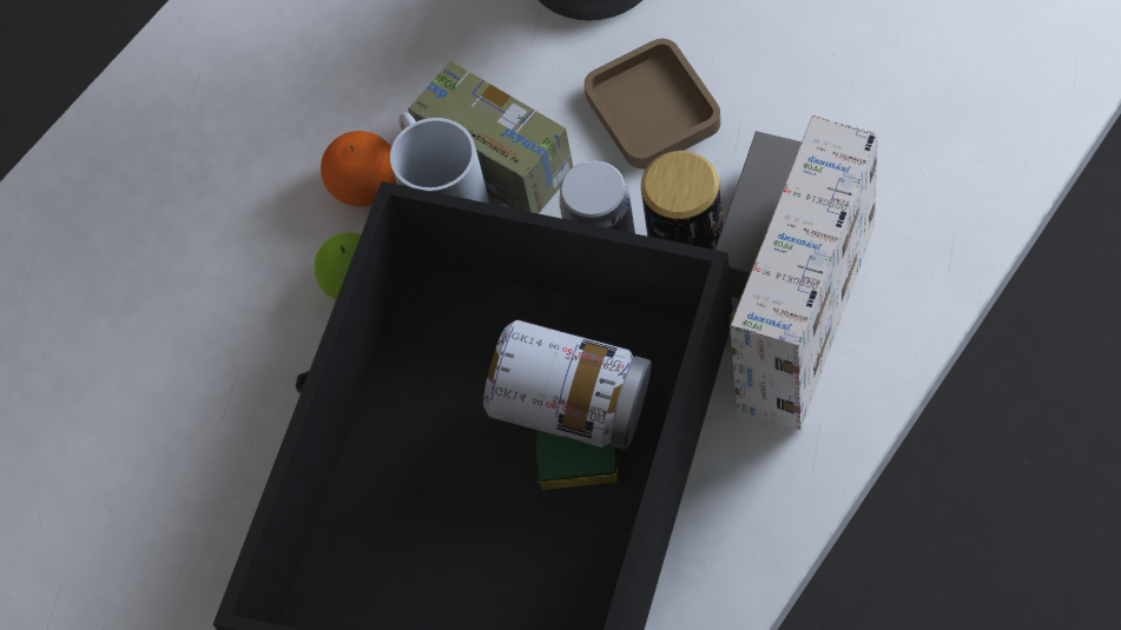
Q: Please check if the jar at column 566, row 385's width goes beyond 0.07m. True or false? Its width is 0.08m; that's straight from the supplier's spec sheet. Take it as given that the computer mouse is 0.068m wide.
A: true
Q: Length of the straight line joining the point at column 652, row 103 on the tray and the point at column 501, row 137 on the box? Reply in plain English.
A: It comes to 0.16m.
